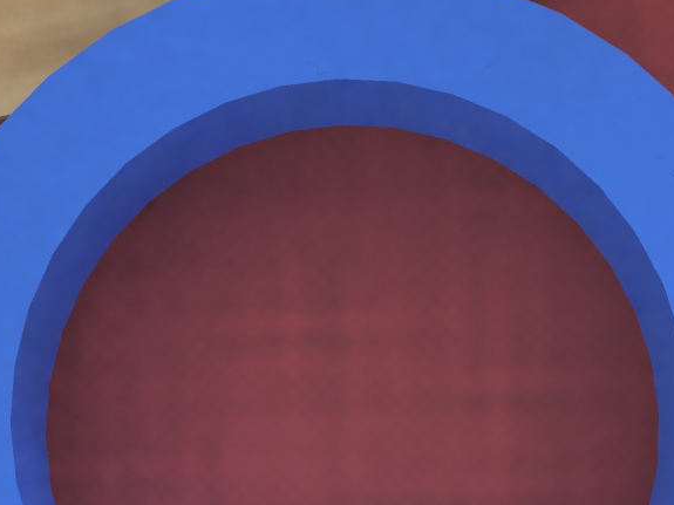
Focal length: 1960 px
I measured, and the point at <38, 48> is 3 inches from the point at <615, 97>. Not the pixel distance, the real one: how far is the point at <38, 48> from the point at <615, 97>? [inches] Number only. 3
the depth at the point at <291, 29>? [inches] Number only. 9
